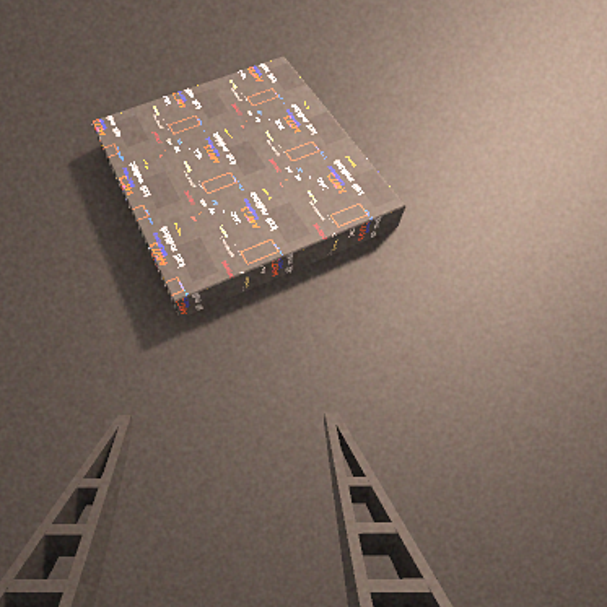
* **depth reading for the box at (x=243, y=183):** 321 mm
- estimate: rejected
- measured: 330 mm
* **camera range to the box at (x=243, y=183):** 330 mm
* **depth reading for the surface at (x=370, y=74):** 435 mm
